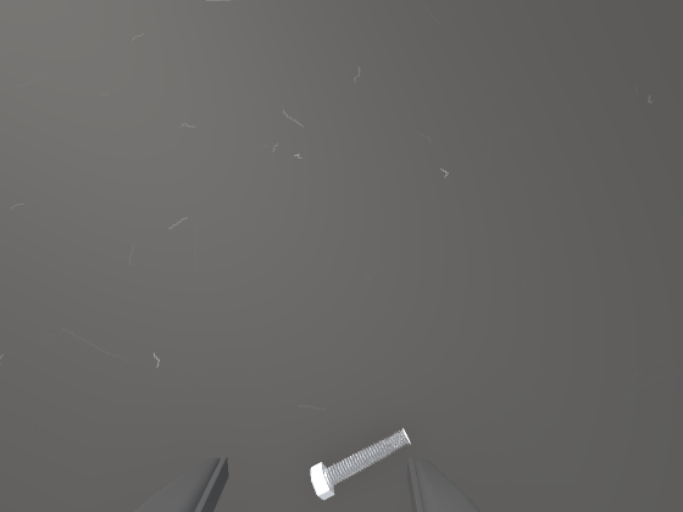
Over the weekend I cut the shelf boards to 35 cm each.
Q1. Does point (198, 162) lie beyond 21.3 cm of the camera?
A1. no

